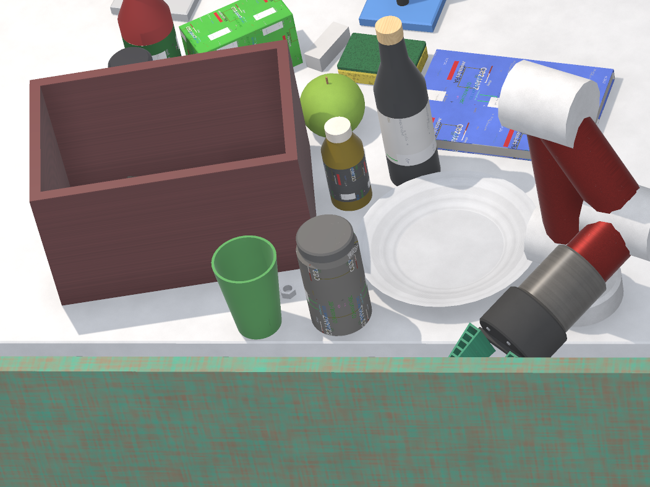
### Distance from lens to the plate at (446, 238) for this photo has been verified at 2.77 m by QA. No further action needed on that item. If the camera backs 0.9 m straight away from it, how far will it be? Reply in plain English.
That would be 3.67 m.

